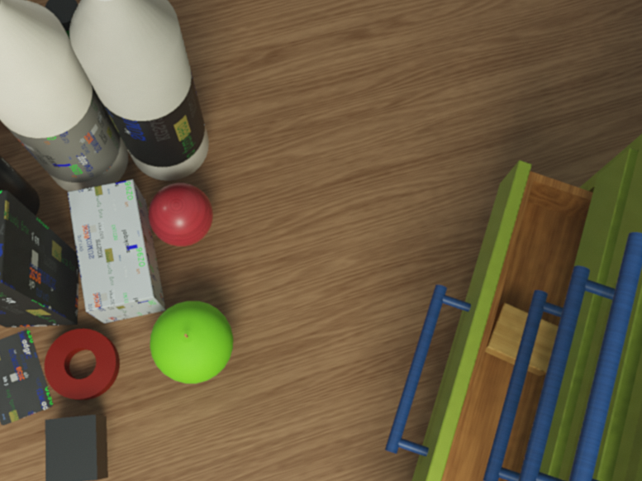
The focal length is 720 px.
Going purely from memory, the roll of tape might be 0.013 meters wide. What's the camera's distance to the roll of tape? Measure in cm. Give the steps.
Physical span ≈ 7.4 cm
Edge pixels: (45, 364), (119, 364)
Span in the image = 119 − 45 = 74 px
Distance from the camera = focal length × physical span / span in the image = 720 × 7.4 / 74 = 72.0 cm
